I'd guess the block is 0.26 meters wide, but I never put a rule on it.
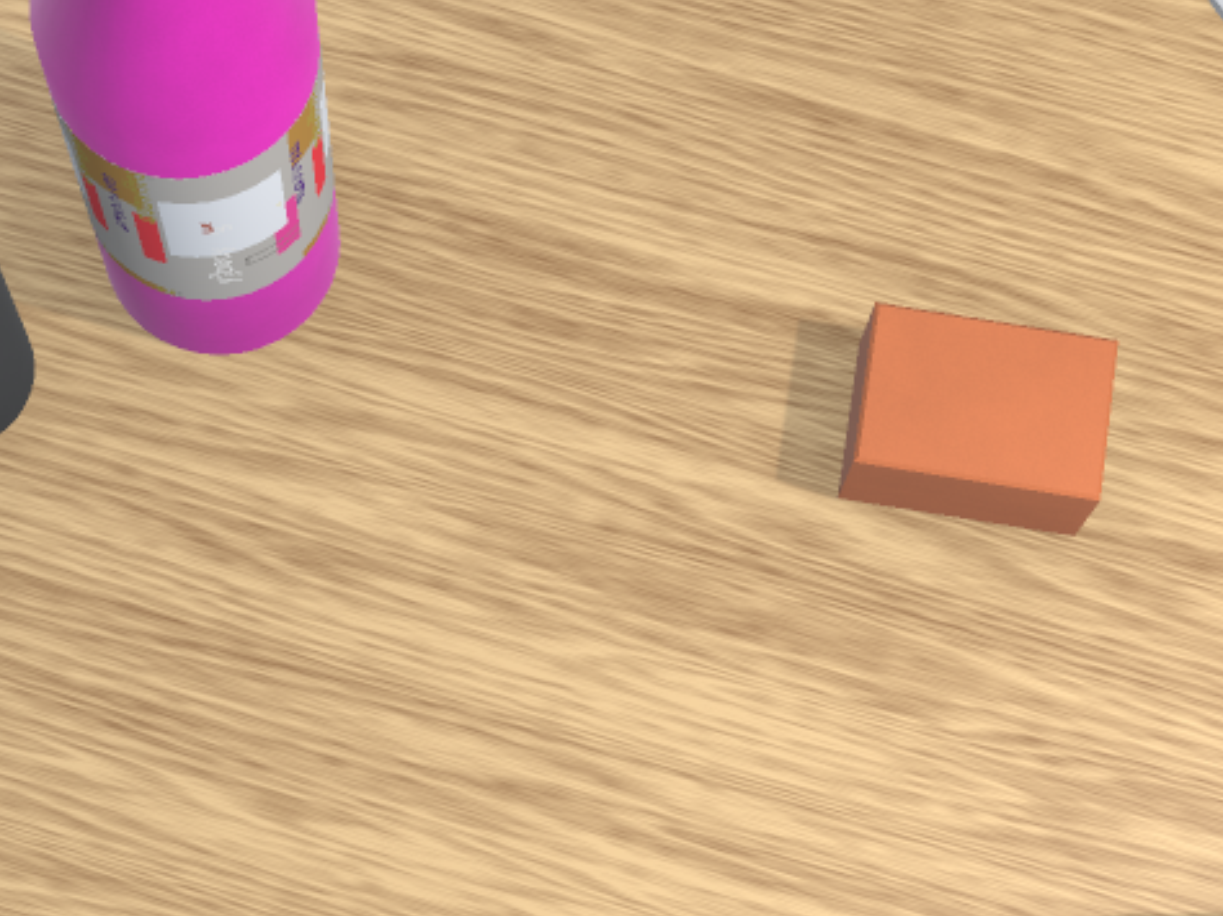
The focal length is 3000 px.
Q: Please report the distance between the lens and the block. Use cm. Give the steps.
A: Actual size ≈ 6.0 cm
Edge pixels: (853, 399), (1105, 439)
Apparent size = √((1105 − 853)² + (439 − 399)²) = 255 px
Distance = focal length × actual size ÷ apparent size = 3000 × 6.0 ÷ 255 = 70.6 cm
